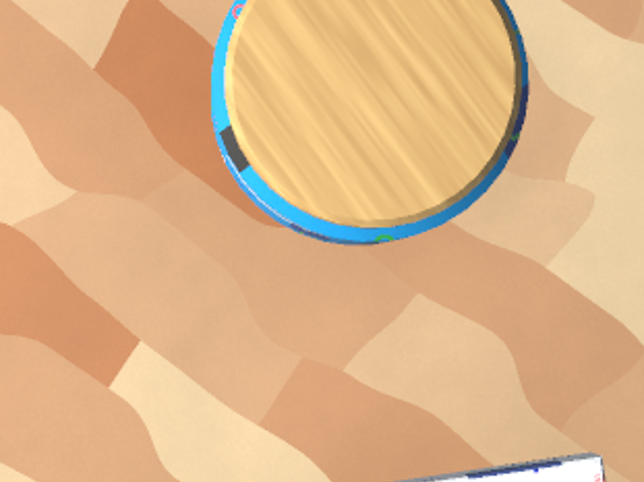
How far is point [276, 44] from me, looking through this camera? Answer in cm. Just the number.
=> 95.6
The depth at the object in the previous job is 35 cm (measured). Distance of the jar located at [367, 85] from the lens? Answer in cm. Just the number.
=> 95.7
